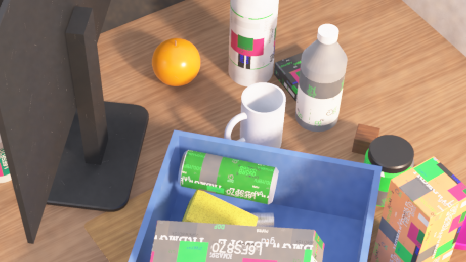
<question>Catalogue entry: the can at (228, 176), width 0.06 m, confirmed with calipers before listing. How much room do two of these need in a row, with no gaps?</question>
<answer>0.12 m.</answer>
